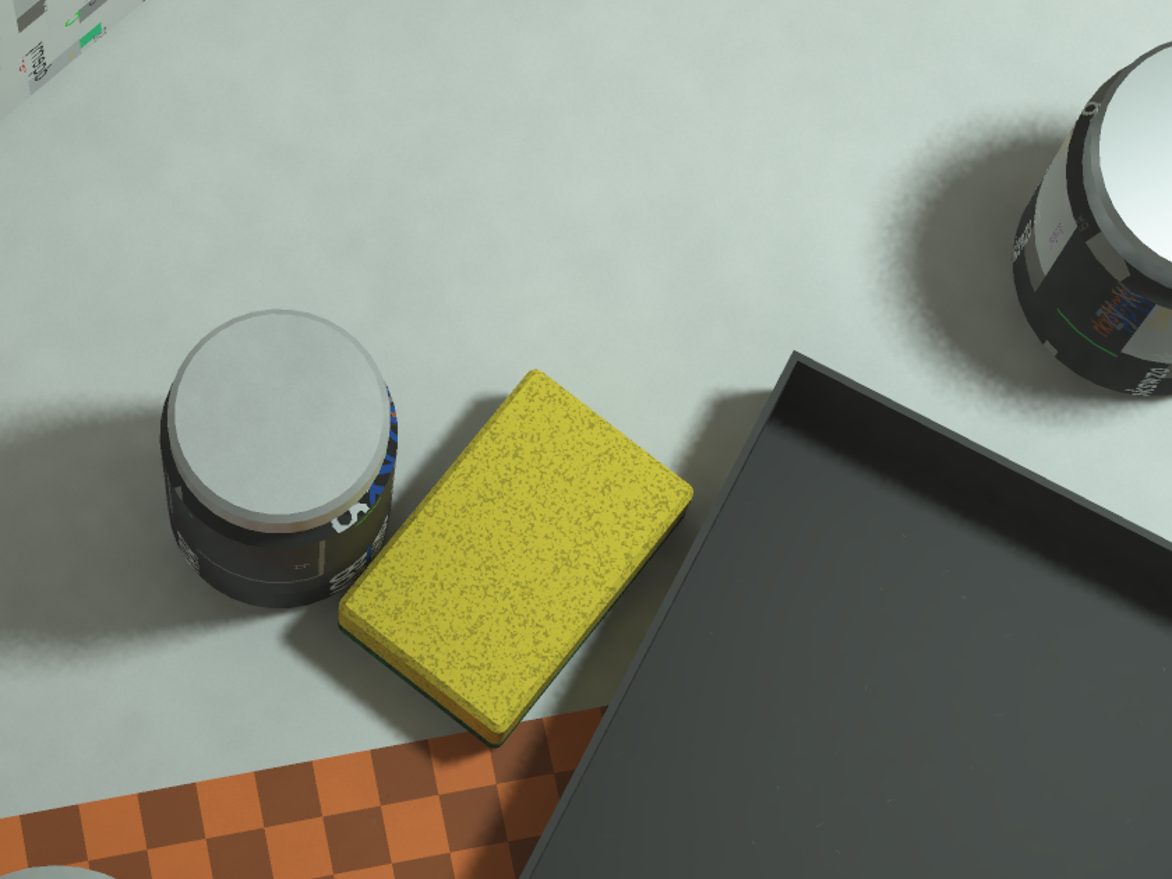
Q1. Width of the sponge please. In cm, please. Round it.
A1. 6 centimetres.

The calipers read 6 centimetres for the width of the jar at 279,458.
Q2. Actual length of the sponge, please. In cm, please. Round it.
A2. 9 centimetres.

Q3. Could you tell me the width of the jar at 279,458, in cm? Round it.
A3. 6 centimetres.

